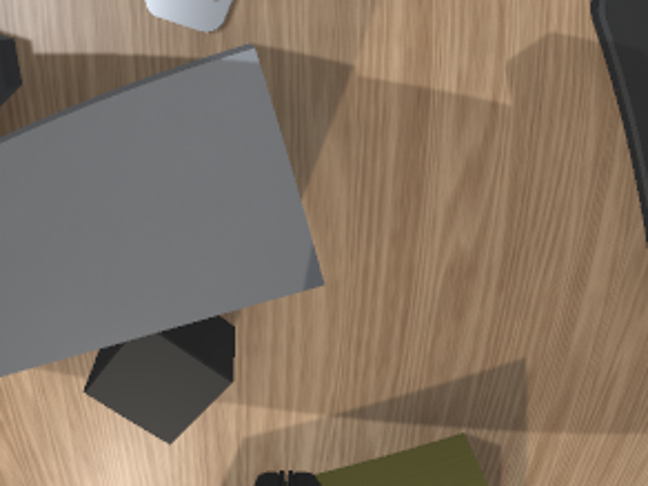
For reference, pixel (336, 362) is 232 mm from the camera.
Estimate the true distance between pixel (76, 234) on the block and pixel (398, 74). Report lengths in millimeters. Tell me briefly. Straight-line distance, pixel (76, 234) on the block to pixel (398, 74): 122 mm.
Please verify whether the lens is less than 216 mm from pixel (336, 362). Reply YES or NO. NO
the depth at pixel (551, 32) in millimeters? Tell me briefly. In camera coordinates, pixel (551, 32) has a depth of 191 mm.
